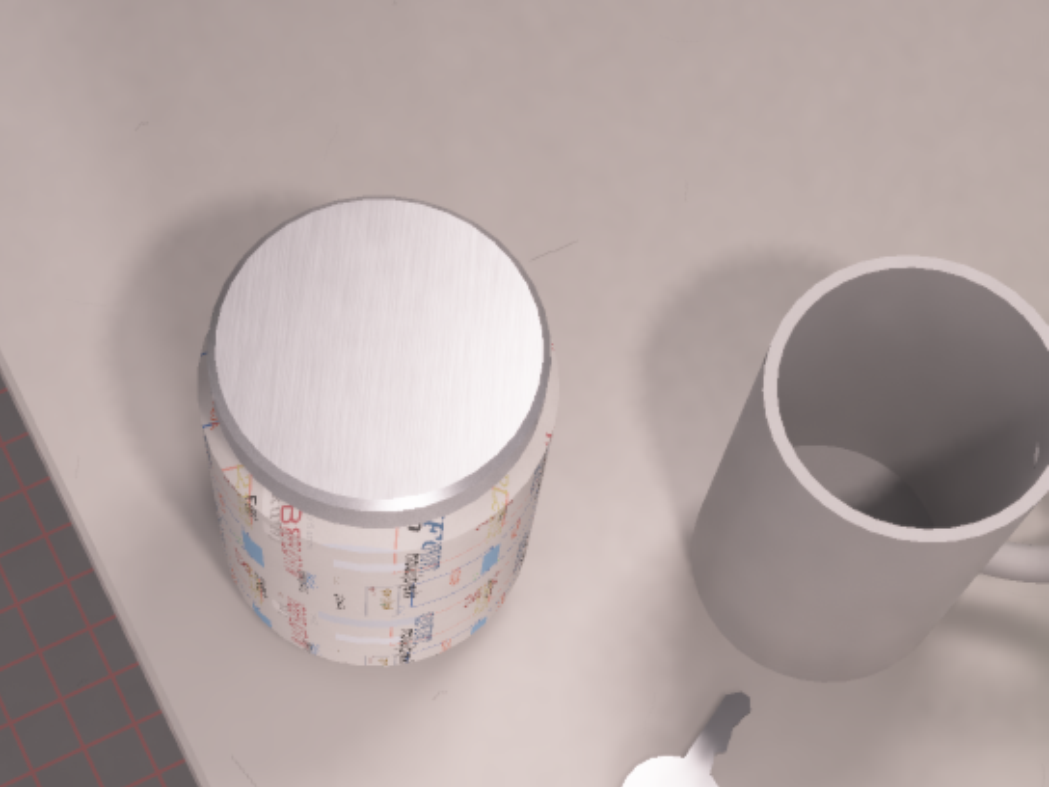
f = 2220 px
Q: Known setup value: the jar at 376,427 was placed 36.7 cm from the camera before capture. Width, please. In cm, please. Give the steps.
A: Depth = 36.7 cm (as stated)
Edge pixels: (203, 431), (552, 431)
Span in pixels = 552 - 203 = 349 px
Physical span = depth × span in pixels / focal length = 36.7 × 349 / 2220 = 5.8 cm
